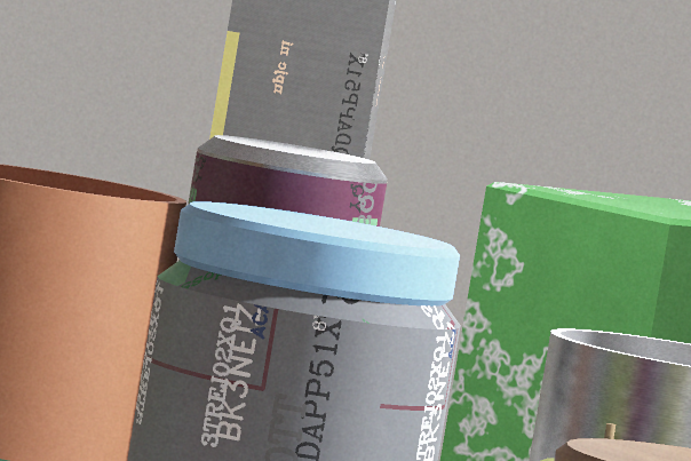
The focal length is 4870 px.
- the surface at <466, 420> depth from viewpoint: 3.4 m
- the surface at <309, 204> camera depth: 1.3 m
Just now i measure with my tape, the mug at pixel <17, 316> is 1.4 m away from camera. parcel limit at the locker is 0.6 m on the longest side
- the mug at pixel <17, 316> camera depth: 1.4 m
